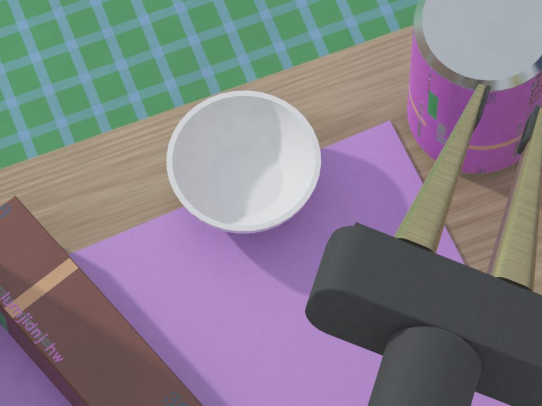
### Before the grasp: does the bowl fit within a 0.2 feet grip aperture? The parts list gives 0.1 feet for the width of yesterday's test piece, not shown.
no

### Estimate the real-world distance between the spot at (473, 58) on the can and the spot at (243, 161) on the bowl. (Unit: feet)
0.5 feet

